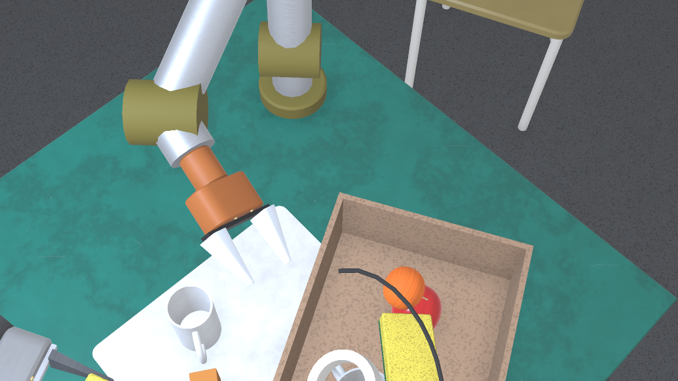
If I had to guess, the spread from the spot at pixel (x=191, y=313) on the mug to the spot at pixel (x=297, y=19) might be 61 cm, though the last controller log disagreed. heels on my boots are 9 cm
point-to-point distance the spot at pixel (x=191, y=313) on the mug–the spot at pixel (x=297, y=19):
49 cm
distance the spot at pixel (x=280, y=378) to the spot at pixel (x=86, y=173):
54 cm
